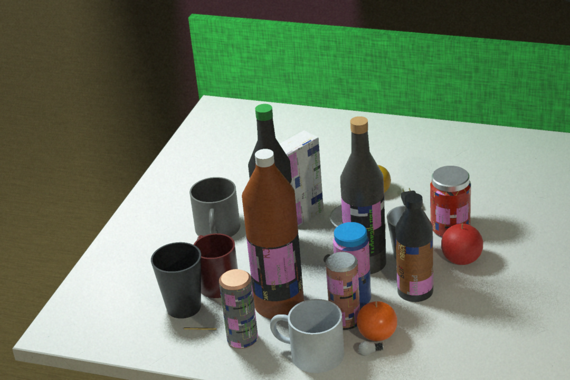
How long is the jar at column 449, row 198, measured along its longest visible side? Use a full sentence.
The longest visible dimension of the jar at column 449, row 198 is 0.11 m.
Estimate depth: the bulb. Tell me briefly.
The camera is separated from the bulb by 1.96 m.
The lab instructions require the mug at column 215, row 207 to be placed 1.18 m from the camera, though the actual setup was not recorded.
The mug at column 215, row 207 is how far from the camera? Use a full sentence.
The distance from the camera to the mug at column 215, row 207 is 2.22 m.
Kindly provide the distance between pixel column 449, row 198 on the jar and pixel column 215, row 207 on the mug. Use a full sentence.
Measured in 3D, the distance from pixel column 449, row 198 on the jar to pixel column 215, row 207 on the mug is 0.44 m.
